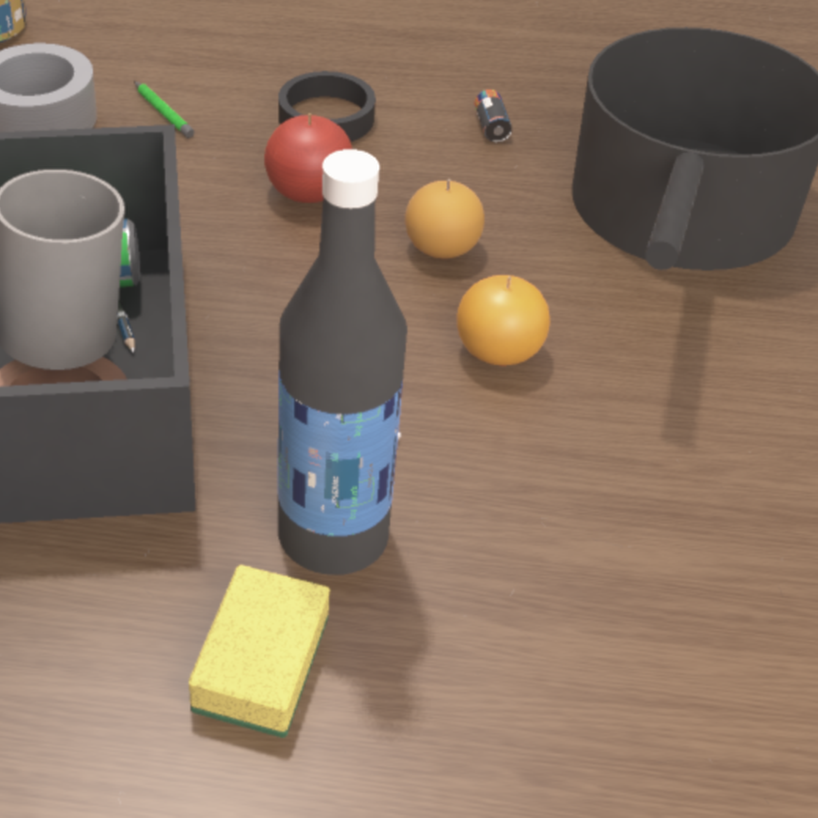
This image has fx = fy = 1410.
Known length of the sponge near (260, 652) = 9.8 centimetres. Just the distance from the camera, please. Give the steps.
Actual span: about 9.8 cm, as given
Endpoints: (232, 723), (284, 576)
Span in pixels = sqrt((284 - 232)^2 + (723 - 576)^2) = 156 px
Depth = focal length * actual span / span in pixels = 1410 * 9.8 / 156 = 88.6 cm
